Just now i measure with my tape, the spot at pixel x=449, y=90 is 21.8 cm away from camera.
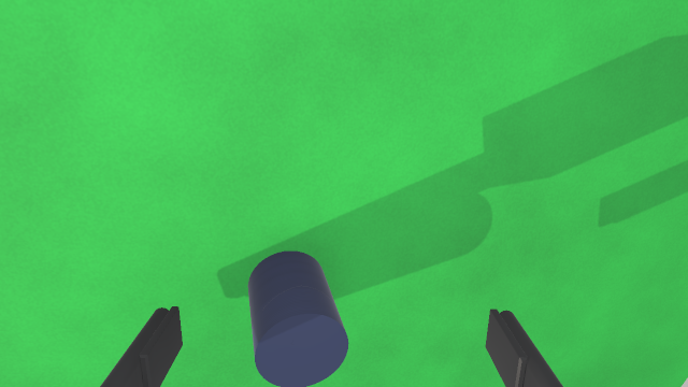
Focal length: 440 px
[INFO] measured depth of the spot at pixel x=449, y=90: 21.8 cm.
